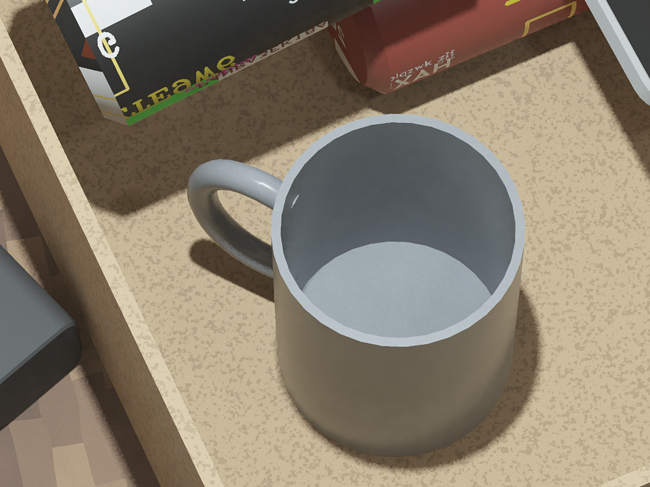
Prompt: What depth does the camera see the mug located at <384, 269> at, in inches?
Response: 50.5 inches.

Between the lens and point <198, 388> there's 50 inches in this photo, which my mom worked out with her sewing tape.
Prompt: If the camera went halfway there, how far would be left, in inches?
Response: 25 inches.

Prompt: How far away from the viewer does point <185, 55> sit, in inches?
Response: 47.1 inches.

